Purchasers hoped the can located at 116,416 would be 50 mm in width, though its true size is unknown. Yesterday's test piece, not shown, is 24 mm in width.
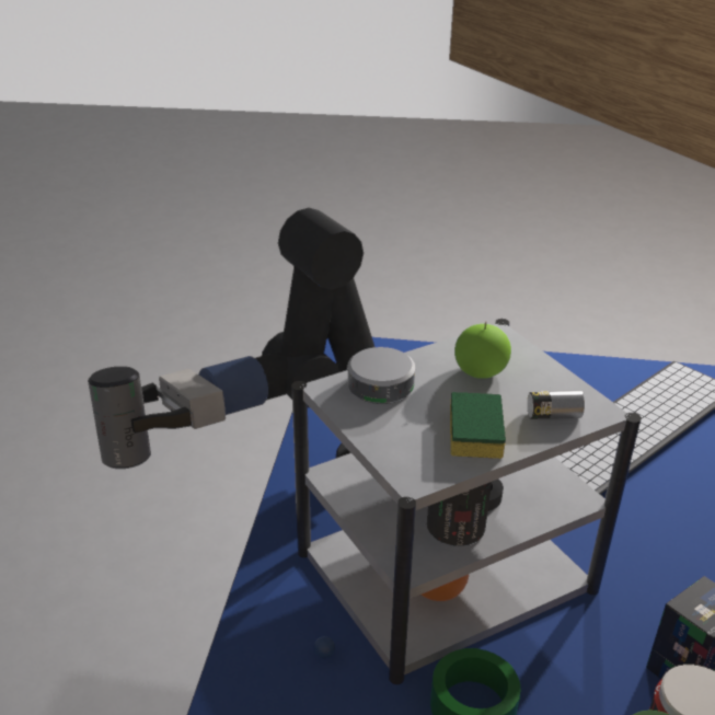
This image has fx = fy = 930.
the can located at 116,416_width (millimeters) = 64
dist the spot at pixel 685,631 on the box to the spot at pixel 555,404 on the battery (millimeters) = 315
